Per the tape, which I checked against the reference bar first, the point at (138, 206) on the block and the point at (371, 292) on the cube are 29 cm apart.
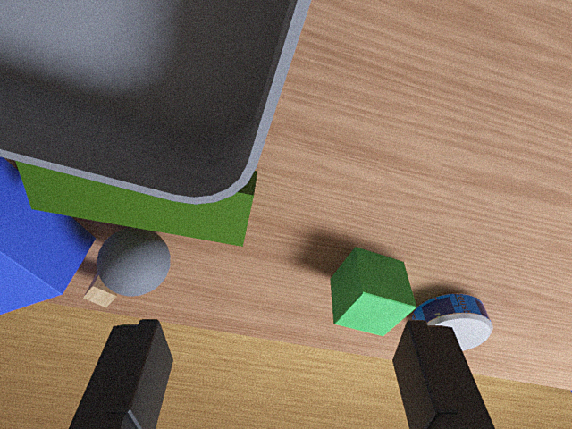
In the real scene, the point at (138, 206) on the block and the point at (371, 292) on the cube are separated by 29 cm, point to point.
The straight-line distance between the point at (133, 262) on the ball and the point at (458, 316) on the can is 45 cm.
